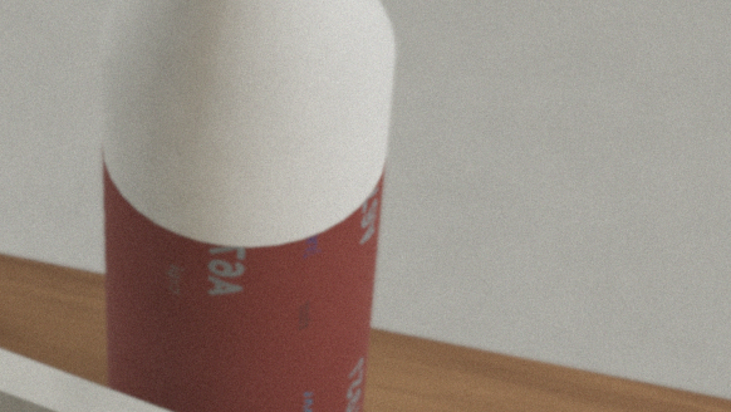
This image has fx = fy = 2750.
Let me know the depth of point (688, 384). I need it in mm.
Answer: 2091 millimeters
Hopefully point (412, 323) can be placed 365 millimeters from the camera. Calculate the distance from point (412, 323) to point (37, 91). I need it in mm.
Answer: 387 millimeters
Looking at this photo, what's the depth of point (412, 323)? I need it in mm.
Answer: 2117 millimeters
